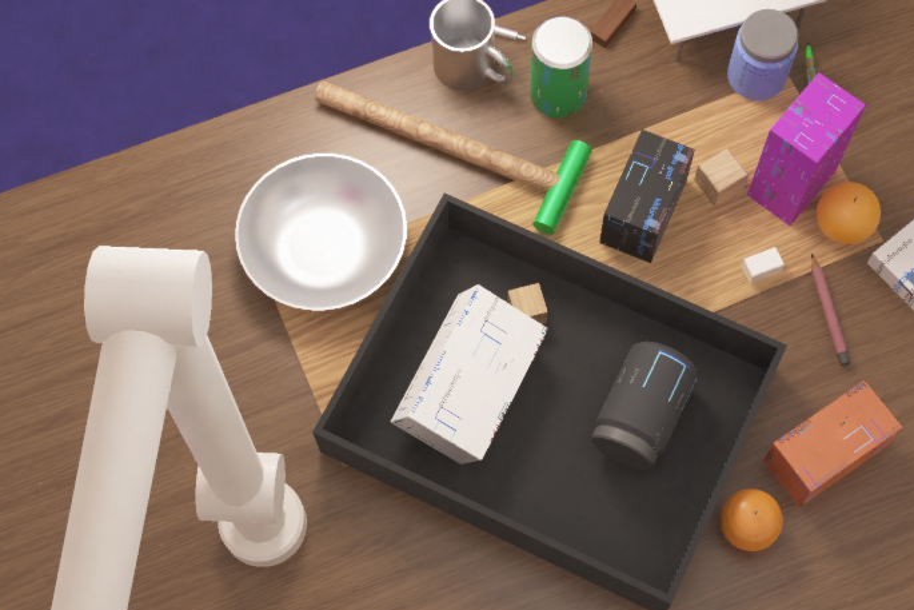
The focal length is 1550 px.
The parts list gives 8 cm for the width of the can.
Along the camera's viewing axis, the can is 214 cm out.
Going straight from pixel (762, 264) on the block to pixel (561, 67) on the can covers 39 cm.
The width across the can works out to 8 cm.
